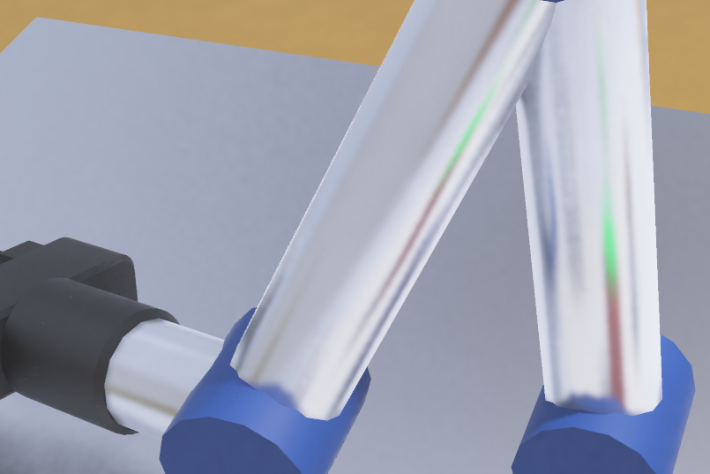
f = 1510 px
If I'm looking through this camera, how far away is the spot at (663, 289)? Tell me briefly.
Maybe 86.8 cm.
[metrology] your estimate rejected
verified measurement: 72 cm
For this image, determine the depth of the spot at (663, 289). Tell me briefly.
Using the given value, 72 cm.
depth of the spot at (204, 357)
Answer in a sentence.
The depth is 51.8 cm.
